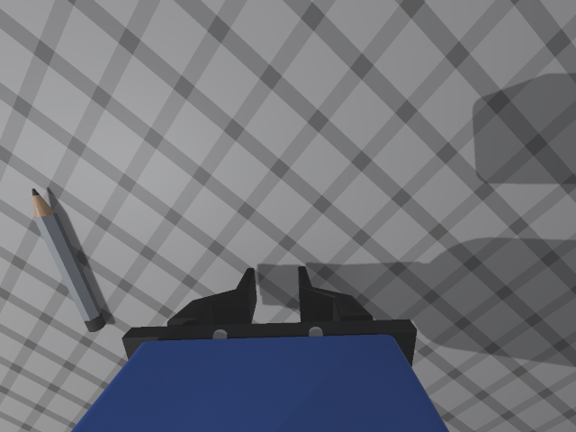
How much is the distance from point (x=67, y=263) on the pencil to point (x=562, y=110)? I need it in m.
Approximately 0.271 m.
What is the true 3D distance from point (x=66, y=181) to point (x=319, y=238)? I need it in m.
Approximately 0.146 m.
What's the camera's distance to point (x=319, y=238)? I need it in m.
Approximately 0.12 m.
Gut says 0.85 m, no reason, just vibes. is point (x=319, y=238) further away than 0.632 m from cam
No.
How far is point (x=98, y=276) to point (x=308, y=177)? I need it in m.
Approximately 0.145 m.
